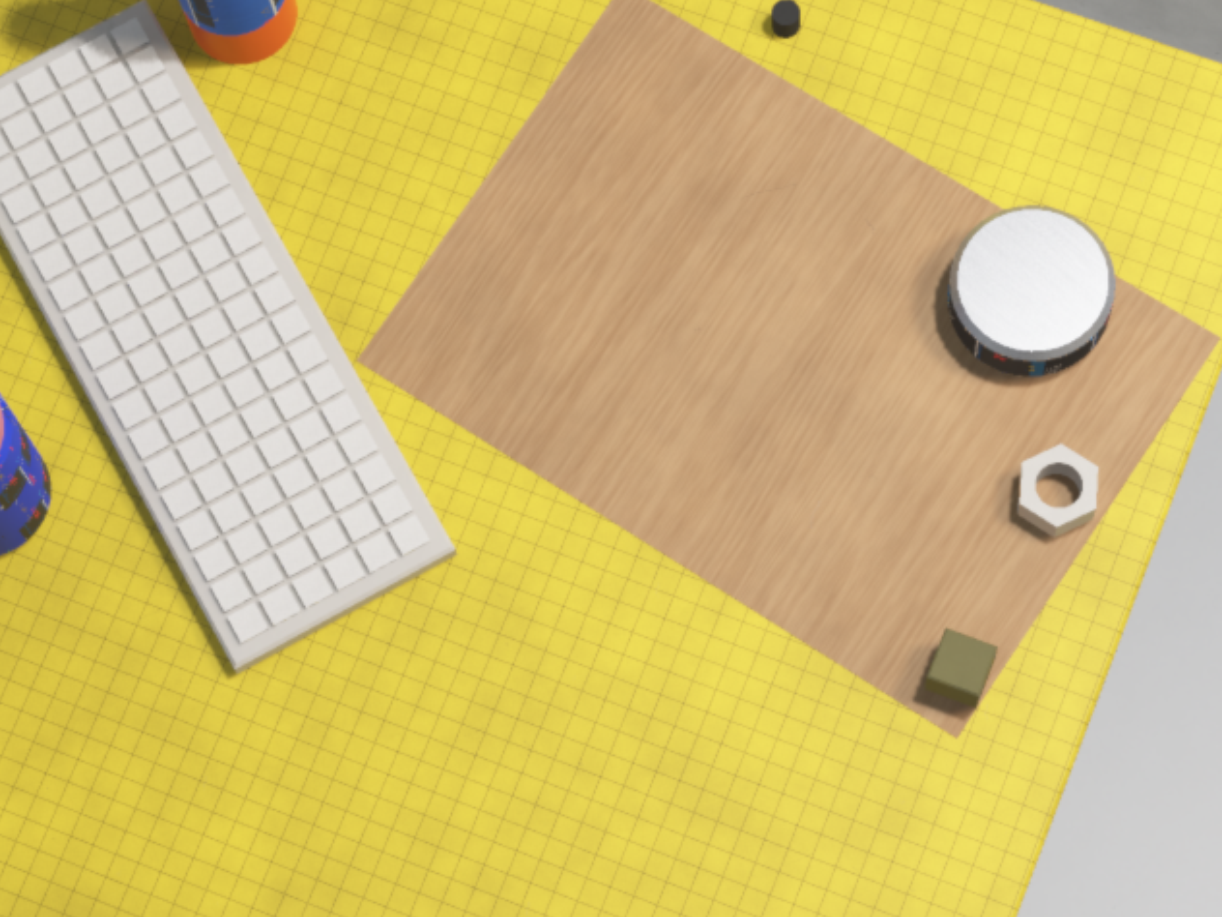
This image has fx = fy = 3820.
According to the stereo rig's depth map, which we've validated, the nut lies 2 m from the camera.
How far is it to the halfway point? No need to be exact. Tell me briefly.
It works out to 1 m.
